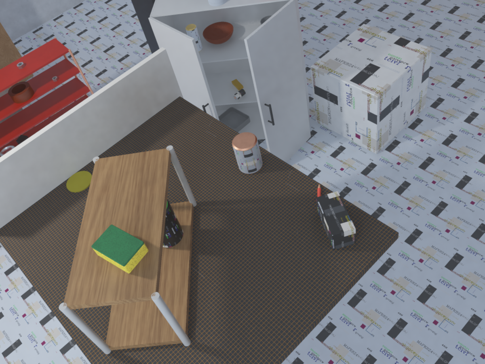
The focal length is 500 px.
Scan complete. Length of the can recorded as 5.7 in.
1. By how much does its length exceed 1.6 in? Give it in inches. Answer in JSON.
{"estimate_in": 4.1}
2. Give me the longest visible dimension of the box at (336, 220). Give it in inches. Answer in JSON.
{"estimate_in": 6.5}
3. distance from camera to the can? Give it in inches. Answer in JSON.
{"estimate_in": 65.7}
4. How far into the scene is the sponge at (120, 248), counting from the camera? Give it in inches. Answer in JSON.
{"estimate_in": 49}
